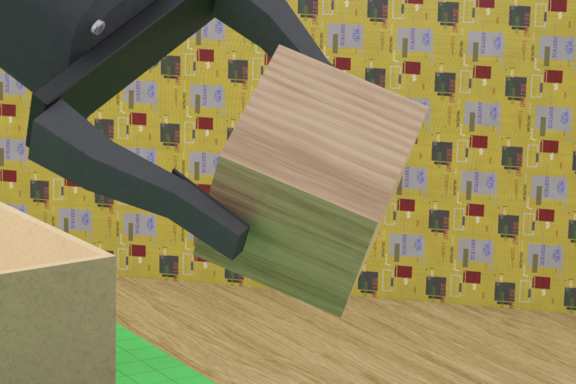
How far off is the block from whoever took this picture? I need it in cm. Depth: 51.6 centimeters.
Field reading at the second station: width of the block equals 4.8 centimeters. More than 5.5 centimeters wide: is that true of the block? No
